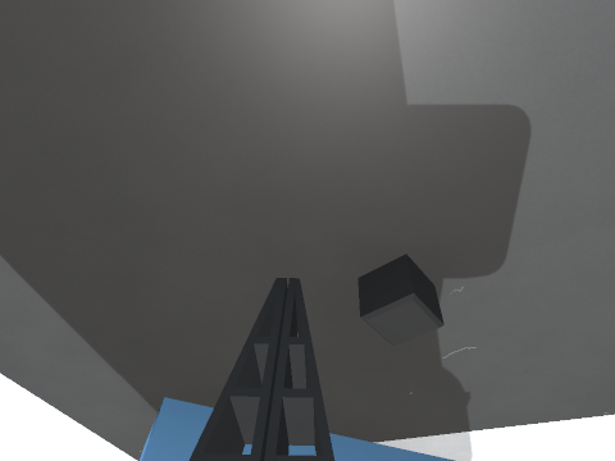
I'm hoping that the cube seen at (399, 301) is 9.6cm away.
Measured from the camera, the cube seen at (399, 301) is 10.8cm away.
